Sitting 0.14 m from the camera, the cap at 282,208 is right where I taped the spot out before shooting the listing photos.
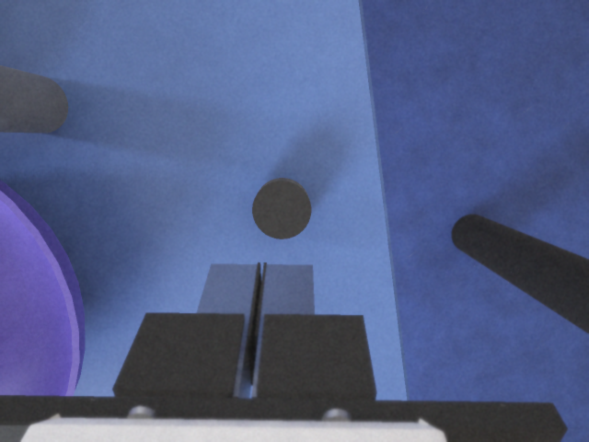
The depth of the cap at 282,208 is 0.14 m.
